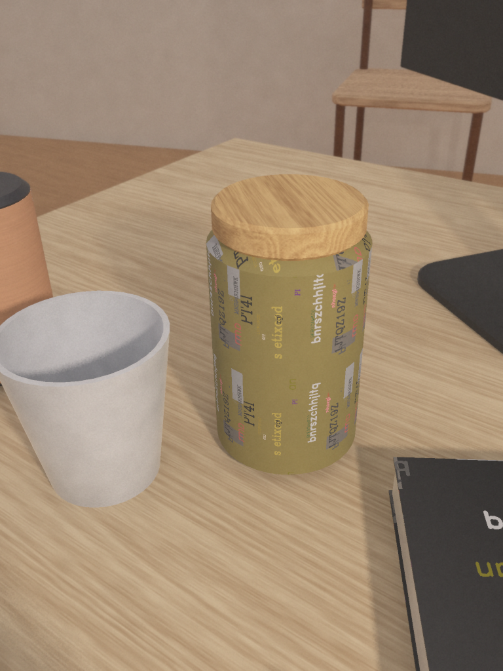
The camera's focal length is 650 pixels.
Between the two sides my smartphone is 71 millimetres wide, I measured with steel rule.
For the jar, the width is 74 millimetres.
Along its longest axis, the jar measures 152 millimetres.
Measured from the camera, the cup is 287 millimetres away.
